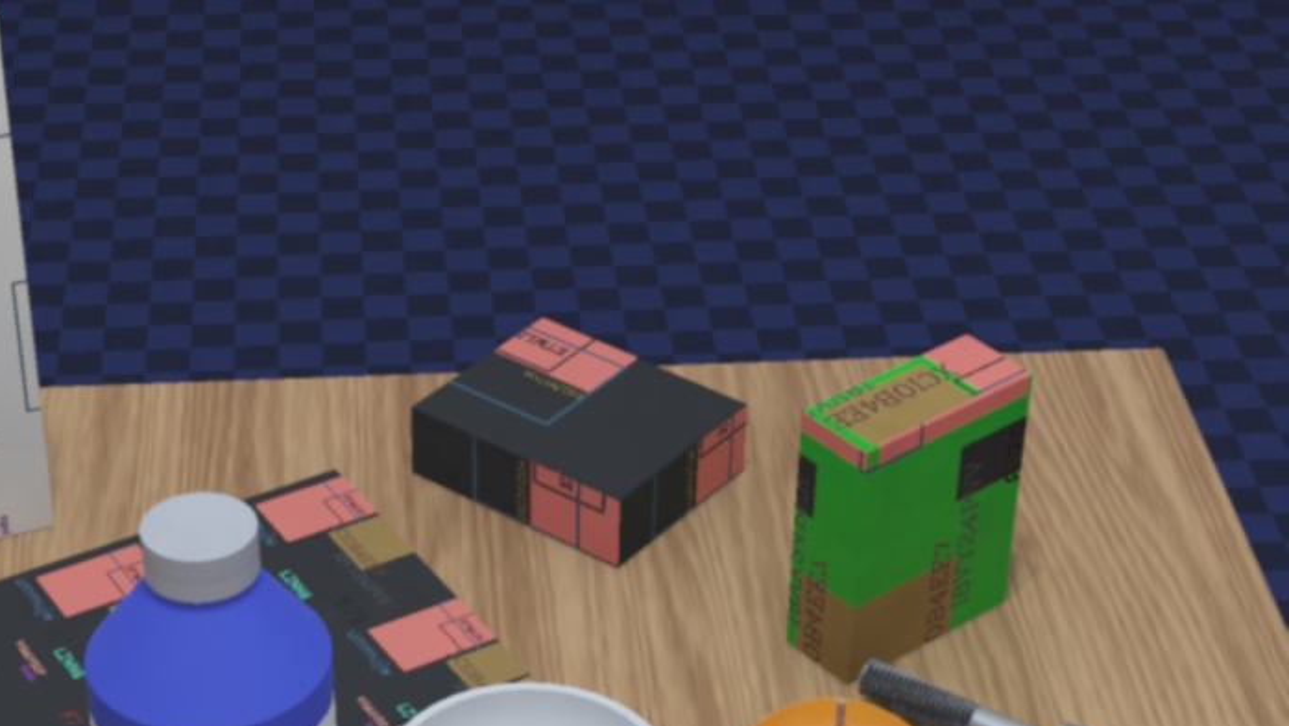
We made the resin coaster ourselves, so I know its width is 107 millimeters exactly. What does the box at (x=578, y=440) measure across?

97 millimeters.

